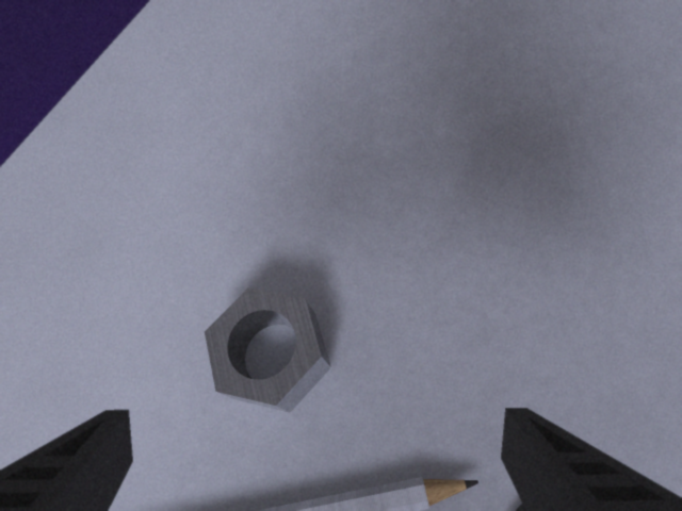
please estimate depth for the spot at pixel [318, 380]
Around 20.1 cm

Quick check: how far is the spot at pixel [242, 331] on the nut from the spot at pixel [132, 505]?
Around 7.3 cm

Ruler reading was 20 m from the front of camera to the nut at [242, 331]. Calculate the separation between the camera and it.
It looks closer to 20.2 cm, so I'd double-check that 20 m.

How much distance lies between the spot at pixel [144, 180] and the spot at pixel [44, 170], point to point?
Around 5.4 cm

